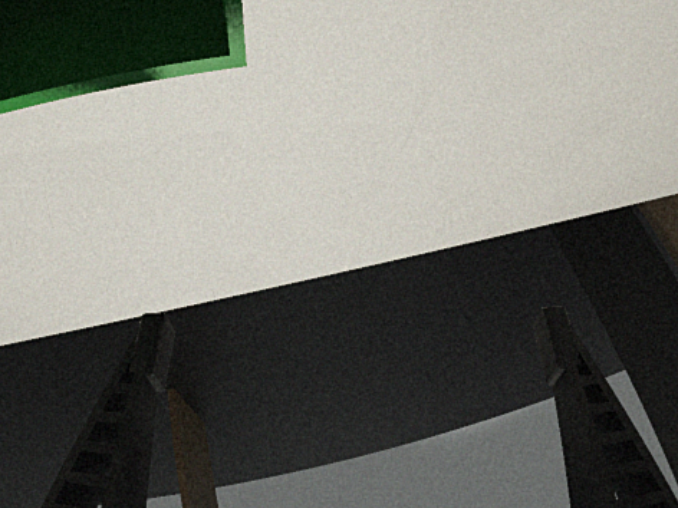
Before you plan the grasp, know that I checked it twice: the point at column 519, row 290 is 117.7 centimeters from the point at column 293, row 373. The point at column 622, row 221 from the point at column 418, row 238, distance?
about 130.6 centimeters

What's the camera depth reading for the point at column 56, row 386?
about 212.2 centimeters

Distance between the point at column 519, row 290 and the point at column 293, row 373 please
117.7 centimeters

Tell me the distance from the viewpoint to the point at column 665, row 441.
about 105.2 centimeters

